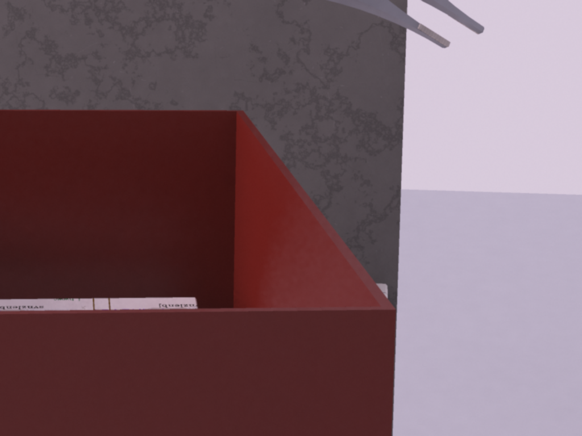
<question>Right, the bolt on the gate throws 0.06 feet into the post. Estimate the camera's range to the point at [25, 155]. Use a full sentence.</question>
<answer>The distance between the lens and the point at [25, 155] is 4 feet.</answer>
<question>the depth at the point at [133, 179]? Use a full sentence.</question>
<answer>In camera coordinates, the point at [133, 179] has a depth of 4 feet.</answer>
